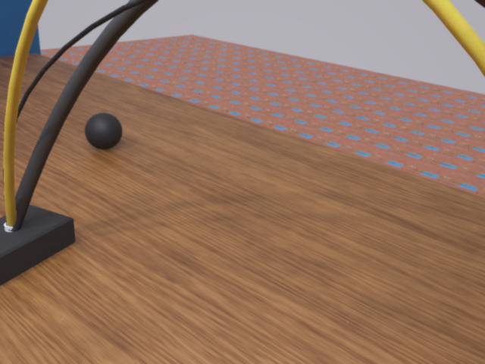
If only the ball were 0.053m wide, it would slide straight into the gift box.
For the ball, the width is 0.048m.
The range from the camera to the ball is 0.763m.
